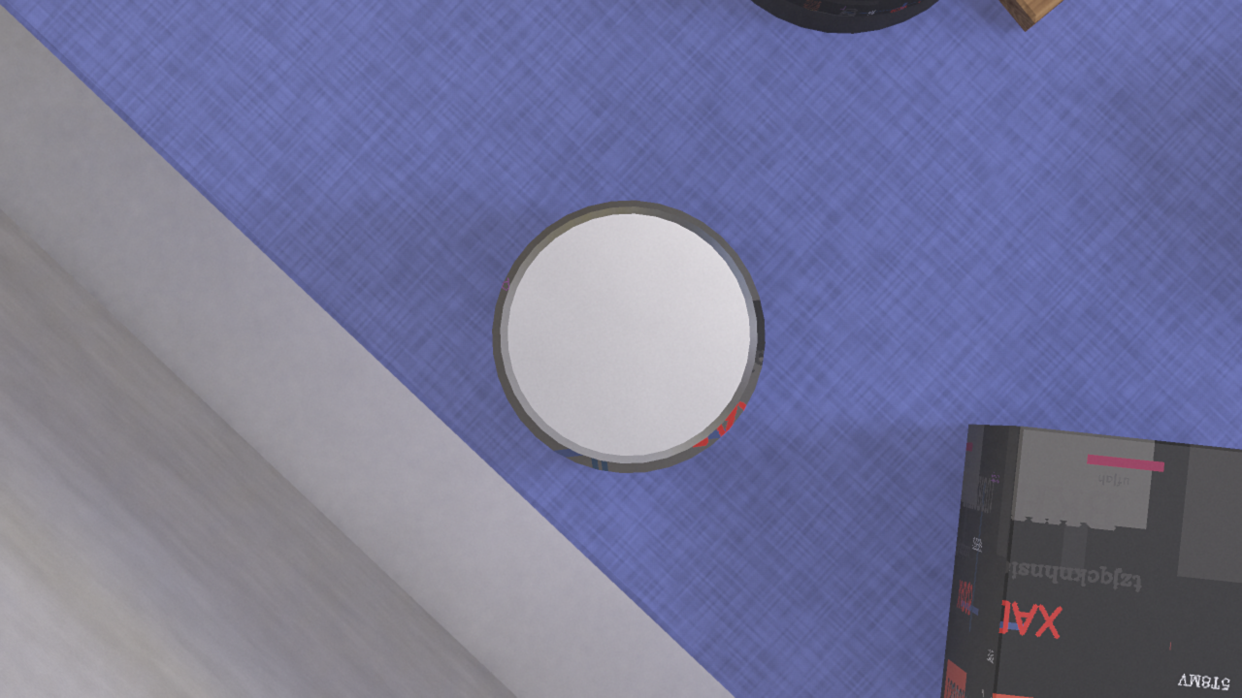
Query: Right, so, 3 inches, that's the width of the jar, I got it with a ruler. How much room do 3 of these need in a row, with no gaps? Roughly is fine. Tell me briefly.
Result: That would be 9 inches.
